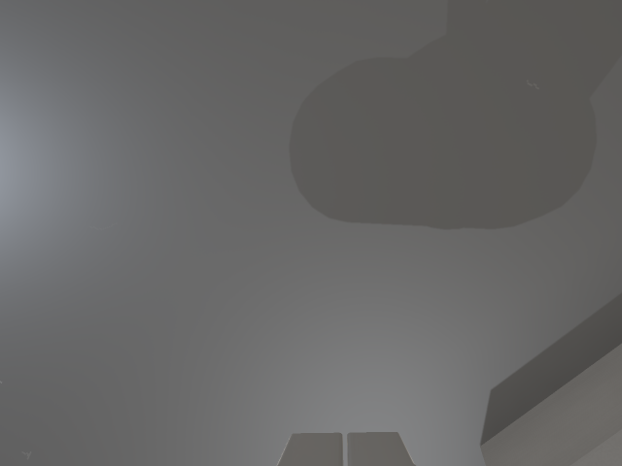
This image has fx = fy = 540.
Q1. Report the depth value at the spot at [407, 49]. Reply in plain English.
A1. Maybe 23.2 centimetres.

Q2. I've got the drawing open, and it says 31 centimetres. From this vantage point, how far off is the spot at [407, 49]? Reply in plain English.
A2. 31 centimetres.

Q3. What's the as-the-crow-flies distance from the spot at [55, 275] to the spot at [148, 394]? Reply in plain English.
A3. 9.7 centimetres

